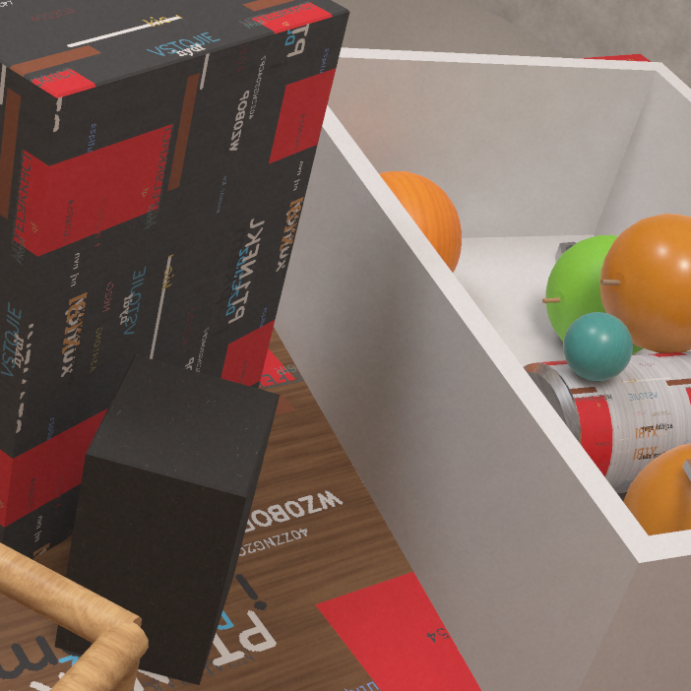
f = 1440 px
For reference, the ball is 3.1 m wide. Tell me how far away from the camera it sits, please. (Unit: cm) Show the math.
3.1 m can't be right, so I'll go by the picture.
Real size ~ 3.1 cm
Endpoints: (563, 346), (632, 346)
Size in pixels = 632 - 563 = 69 px
Distance from the camera = focal length * real size / size in pixels = 1440 * 3.1 / 69 = 64.7 cm
